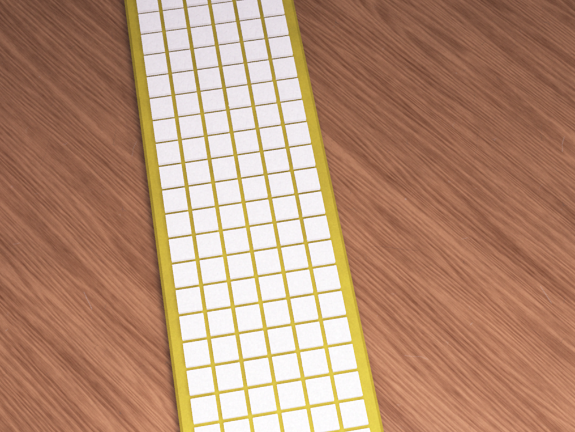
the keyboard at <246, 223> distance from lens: 734 millimetres
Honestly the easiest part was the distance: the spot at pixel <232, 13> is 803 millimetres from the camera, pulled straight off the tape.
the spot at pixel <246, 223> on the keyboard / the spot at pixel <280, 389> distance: 123 millimetres
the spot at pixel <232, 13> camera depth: 803 millimetres
